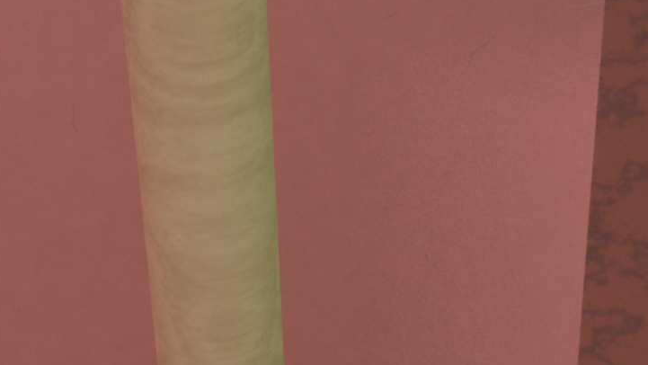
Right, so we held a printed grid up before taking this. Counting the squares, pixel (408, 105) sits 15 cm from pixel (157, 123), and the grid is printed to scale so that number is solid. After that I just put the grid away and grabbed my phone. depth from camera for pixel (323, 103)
Around 41.7 cm.
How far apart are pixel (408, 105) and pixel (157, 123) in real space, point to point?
15 cm.
